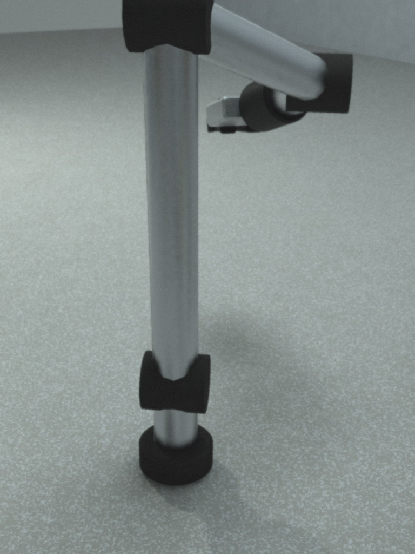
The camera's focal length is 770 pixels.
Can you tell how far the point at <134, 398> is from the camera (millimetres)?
Close to 1021mm.
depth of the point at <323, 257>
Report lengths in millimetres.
It's 1481mm away.
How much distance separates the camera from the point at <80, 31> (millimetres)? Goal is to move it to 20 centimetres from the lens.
4840mm.
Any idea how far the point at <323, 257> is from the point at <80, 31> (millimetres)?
About 3815mm apart.
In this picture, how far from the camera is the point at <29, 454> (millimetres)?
Roughly 909mm from the viewpoint.
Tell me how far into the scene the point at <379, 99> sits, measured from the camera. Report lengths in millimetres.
Looks like 2938mm.
